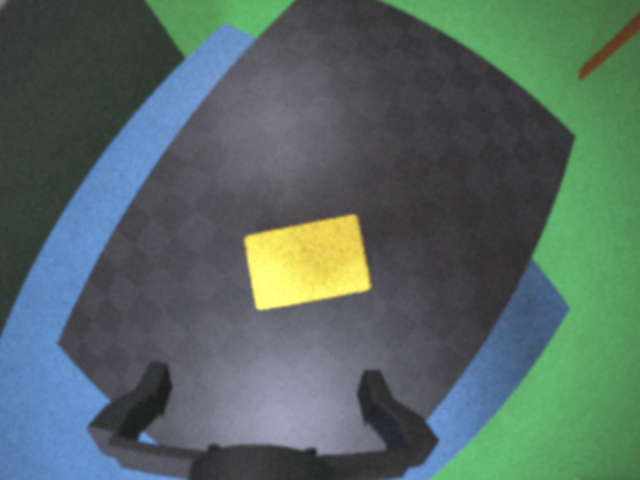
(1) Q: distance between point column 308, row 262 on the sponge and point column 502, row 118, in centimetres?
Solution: About 27.3 cm.
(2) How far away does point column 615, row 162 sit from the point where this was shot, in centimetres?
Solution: About 116.6 cm.
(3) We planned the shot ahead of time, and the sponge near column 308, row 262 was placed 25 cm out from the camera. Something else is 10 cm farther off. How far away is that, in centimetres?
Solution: 35 cm.
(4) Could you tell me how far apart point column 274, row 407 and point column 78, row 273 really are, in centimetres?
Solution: About 26.8 cm.
